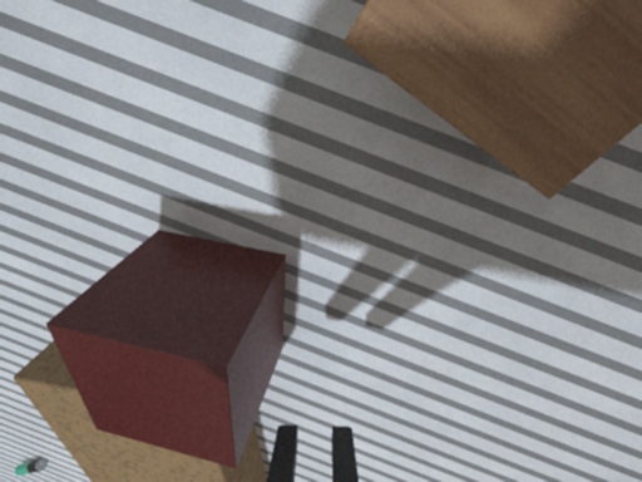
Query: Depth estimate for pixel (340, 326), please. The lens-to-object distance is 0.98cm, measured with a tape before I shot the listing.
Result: 0.98cm can't be right. It looks like about 16.4cm.
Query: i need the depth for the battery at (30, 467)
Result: Roughly 33.1cm.
